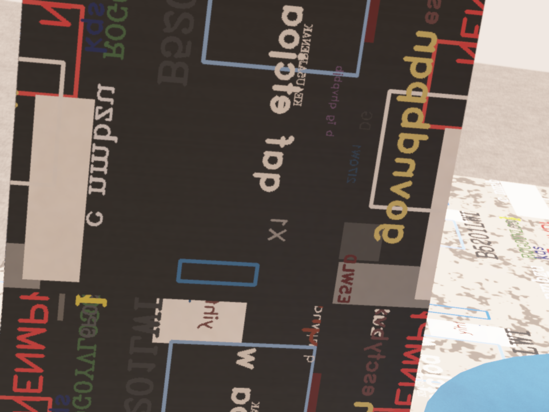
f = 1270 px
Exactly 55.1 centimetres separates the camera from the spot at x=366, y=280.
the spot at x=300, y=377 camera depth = 56.1 centimetres
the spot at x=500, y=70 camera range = 506 centimetres
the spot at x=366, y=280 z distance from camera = 55.1 centimetres
